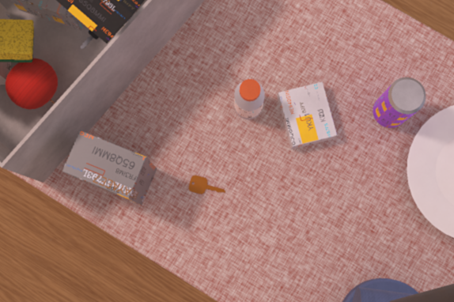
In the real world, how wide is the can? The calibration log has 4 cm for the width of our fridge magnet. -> 4.9 cm
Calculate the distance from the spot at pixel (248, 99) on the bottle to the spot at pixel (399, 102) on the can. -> 21.1 cm
